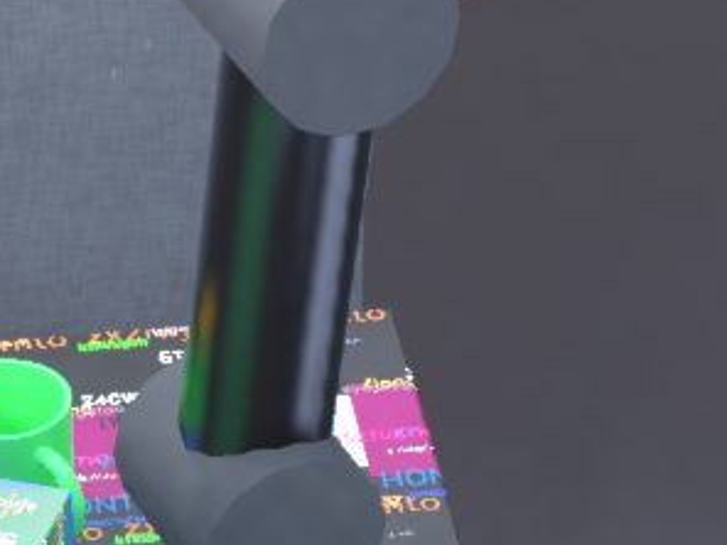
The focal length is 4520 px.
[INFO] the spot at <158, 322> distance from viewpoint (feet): 9.1
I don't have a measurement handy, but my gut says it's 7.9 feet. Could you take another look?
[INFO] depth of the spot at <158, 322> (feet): 9.1
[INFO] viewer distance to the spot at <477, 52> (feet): 13.8
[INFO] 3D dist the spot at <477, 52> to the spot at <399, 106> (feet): 7
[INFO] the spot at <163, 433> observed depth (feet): 7.3
